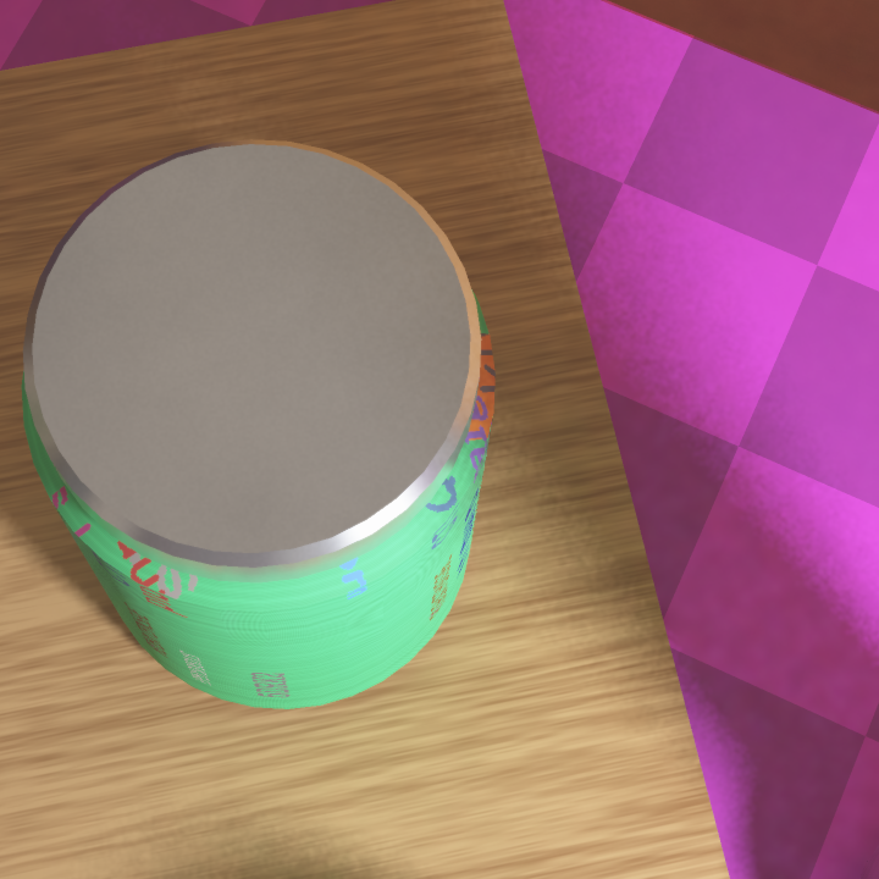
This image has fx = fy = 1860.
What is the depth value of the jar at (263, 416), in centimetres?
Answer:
32.6cm
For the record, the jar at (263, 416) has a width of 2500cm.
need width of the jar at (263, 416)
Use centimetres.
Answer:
That 2500cm doesn't fit this picture. I'd estimate 8.5cm.
